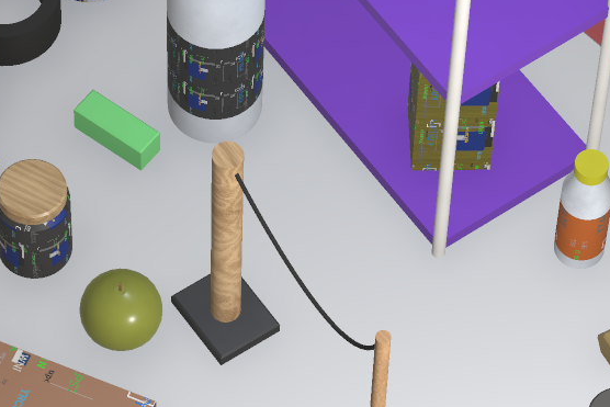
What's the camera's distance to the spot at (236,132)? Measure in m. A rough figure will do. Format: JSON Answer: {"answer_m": 3.8}
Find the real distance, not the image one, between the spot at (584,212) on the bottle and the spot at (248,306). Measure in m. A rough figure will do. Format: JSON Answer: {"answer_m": 0.3}
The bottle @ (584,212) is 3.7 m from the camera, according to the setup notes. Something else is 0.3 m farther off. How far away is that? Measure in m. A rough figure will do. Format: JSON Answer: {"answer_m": 4}
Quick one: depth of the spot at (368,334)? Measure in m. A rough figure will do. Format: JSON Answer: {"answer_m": 3.7}
